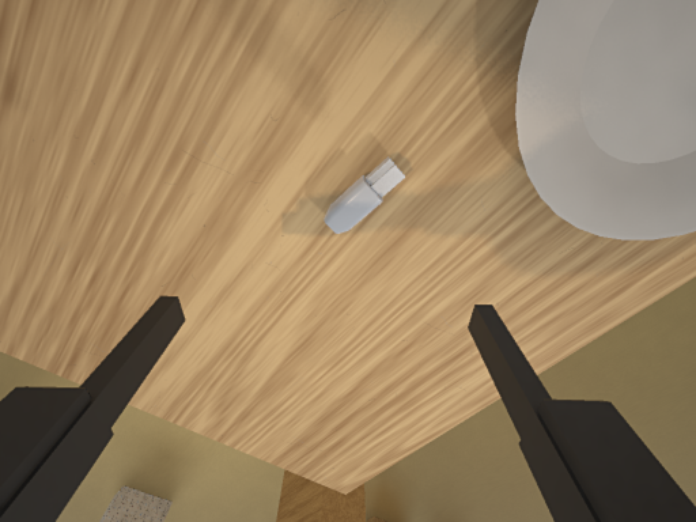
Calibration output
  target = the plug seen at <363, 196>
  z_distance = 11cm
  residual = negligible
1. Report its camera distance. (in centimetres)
11 cm
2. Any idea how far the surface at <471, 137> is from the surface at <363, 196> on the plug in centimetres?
around 4.5 cm
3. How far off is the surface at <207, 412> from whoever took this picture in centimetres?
around 18.6 cm
